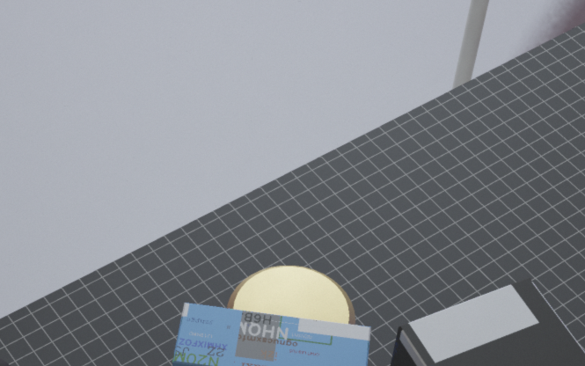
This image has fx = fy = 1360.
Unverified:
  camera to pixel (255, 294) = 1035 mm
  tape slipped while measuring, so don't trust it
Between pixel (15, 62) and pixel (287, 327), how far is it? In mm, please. 1680 mm
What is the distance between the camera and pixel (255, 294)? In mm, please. 781 mm
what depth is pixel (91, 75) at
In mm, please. 2285 mm
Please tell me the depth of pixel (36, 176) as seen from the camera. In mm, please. 2128 mm
